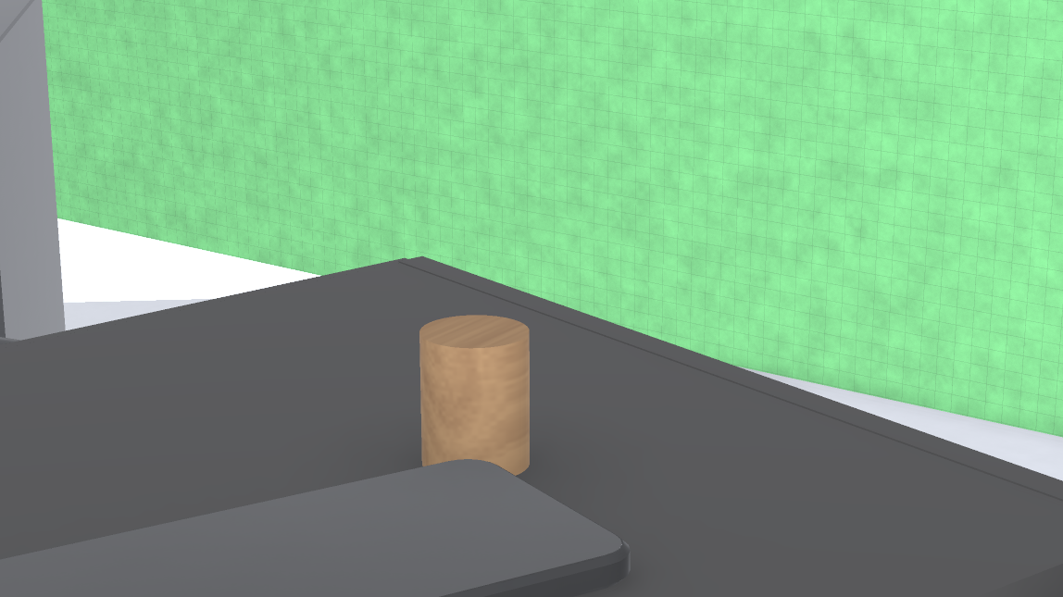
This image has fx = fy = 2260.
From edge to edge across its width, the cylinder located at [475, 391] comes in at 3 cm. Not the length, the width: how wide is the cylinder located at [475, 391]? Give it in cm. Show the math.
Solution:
Physical size: about 3.0 cm, as given
So the width is 3.0 cm.
